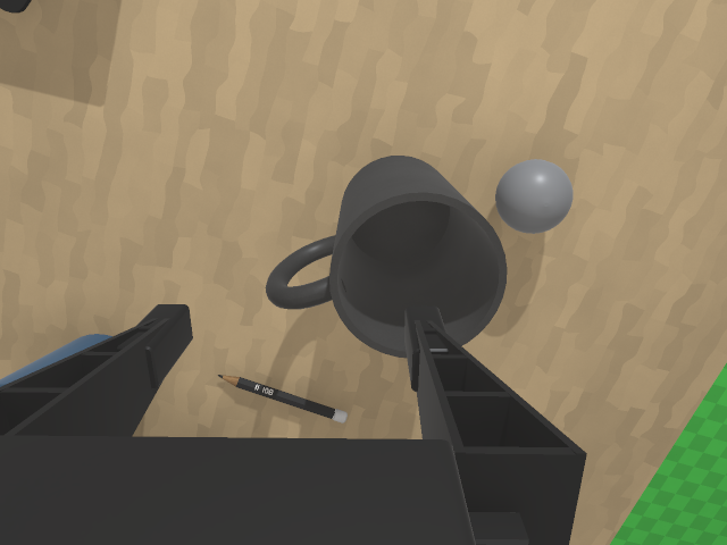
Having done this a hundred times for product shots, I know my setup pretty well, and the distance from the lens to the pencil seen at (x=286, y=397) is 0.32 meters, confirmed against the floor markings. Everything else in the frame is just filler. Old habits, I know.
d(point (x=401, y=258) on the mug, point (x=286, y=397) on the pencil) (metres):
0.12
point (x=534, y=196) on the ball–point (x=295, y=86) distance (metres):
0.137
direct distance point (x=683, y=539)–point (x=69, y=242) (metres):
1.668
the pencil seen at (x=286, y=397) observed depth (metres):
0.32
